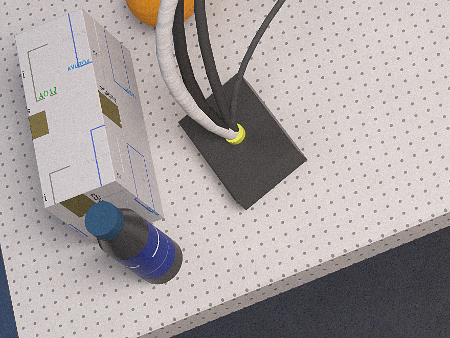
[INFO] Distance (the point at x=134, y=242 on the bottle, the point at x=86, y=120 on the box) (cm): 12
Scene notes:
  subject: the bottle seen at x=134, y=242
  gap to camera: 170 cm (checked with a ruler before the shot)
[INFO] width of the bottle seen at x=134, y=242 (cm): 4
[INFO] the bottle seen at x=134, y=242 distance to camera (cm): 170
